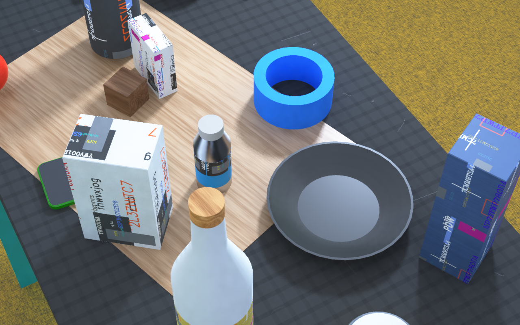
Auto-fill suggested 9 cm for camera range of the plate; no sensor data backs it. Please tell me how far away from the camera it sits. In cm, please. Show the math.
Physical size ≈ 17.7 cm
Endpoints: (267, 200), (412, 200)
Size in pixels = 412 − 267 = 145 px
Focal length ≈ 860 px
Distance from the camera = focal length × physical size / size in pixels = 860 × 17.7 / 145 = 105.0 cm
